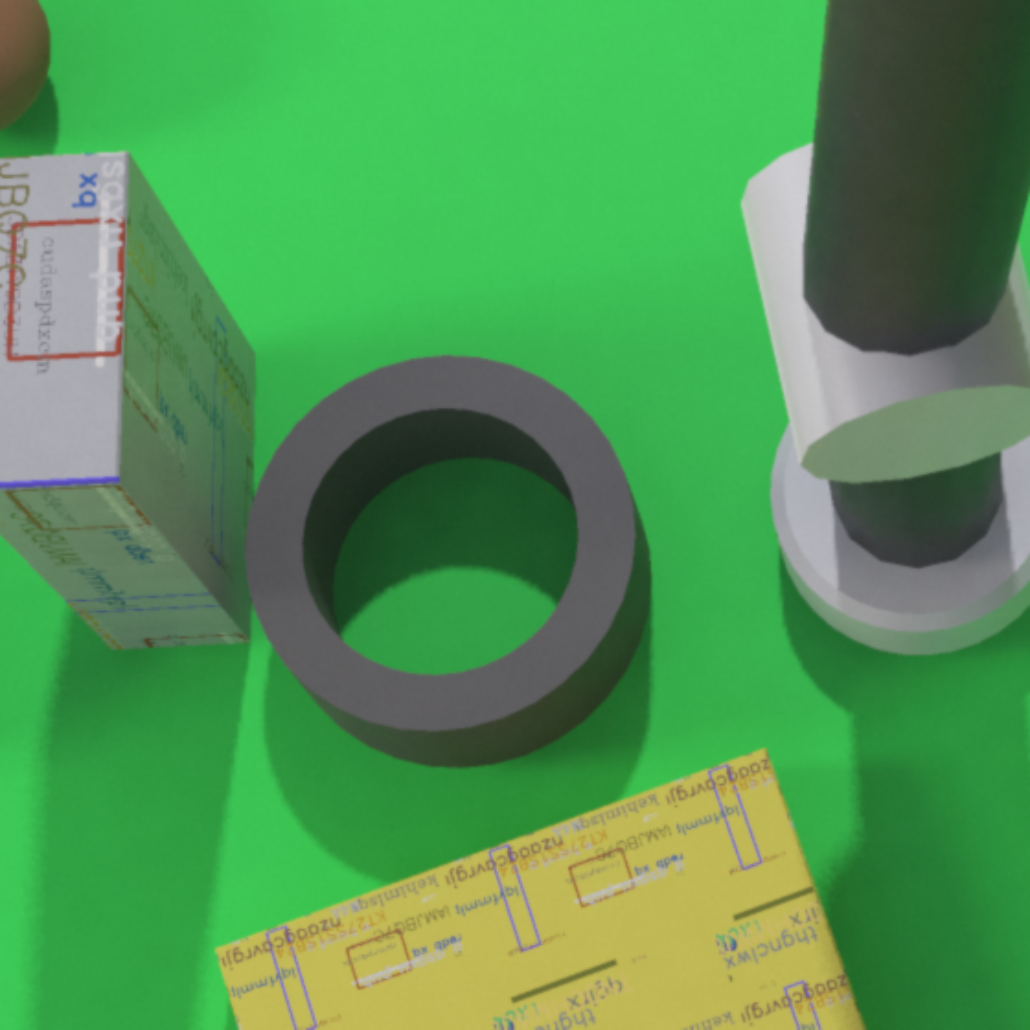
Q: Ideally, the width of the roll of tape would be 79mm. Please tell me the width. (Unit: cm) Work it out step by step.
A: Distance ≈ 101.9 cm
Edge pixels: (294, 673), (611, 447)
Size in pixels = √((611 − 294)² + (673 − 447)²) = 389 px
Focal length ≈ 3710 px
Actual size = distance × size in pixels / focal length = 101.9 × 389 / 3710 = 10.7 cm
